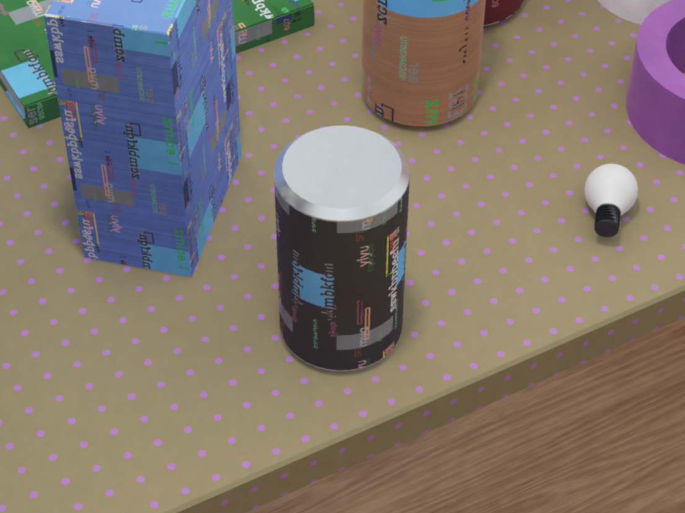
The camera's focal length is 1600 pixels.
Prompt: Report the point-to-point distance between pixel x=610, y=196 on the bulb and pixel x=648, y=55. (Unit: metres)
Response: 0.102 m

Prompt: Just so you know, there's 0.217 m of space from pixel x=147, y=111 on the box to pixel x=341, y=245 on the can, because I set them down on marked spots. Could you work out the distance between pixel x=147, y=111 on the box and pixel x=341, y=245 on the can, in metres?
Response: 0.217 m

